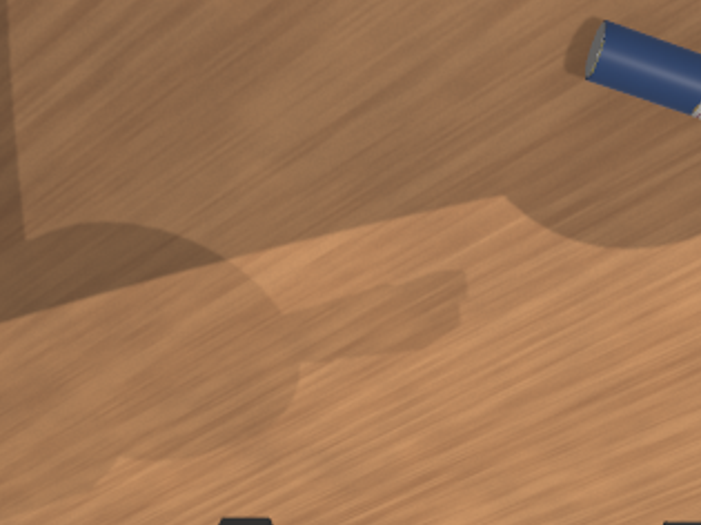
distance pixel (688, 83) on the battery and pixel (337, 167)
0.095 m

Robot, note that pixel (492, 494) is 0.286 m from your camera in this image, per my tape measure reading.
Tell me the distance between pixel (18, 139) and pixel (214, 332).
0.074 m

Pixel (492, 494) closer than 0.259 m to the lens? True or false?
false

